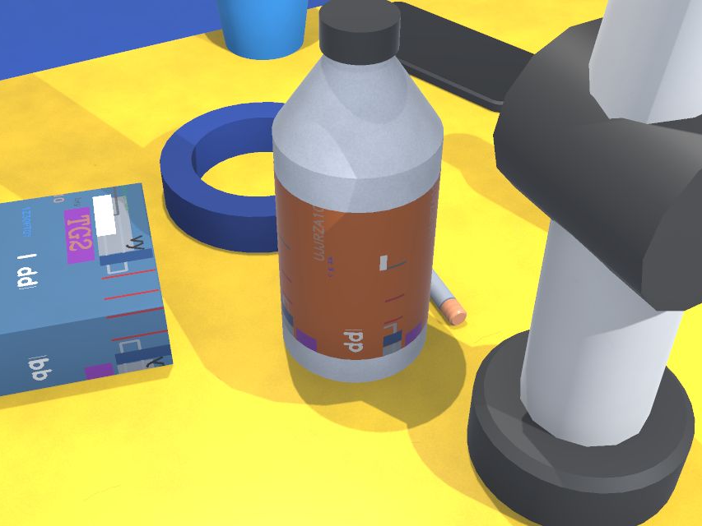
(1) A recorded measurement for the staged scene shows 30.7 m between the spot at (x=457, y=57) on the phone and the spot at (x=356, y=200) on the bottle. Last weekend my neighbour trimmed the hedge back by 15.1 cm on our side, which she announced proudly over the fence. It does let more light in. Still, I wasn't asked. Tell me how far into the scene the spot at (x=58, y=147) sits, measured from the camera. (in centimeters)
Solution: 56.6 cm or so.
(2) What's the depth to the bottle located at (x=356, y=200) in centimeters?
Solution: It's about 36 cm away.
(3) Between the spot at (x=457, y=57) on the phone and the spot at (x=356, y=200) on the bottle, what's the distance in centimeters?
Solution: Roughly 30.7 cm. The 30.7 m figure must have the wrong number or unit.
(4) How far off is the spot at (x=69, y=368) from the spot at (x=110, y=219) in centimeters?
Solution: I'd say 7.7 cm.
